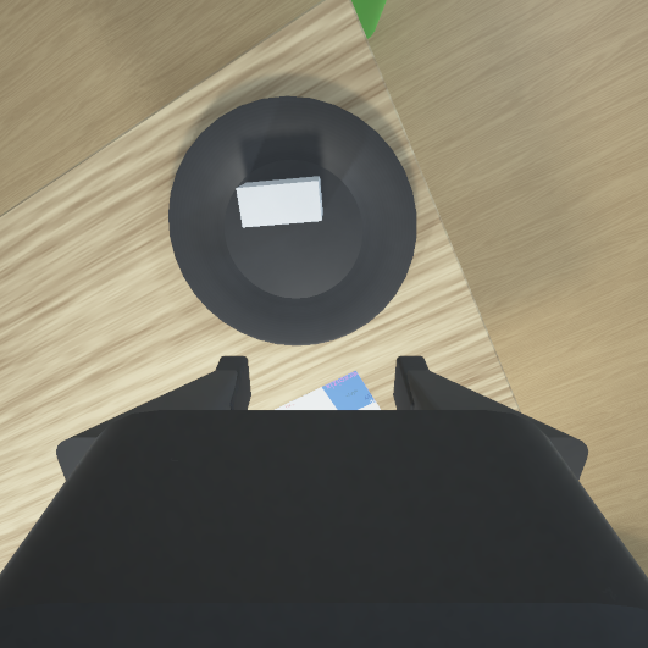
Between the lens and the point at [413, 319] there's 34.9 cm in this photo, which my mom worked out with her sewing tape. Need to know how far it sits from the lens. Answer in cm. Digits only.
34.9
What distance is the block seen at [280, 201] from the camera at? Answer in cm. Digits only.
27.5
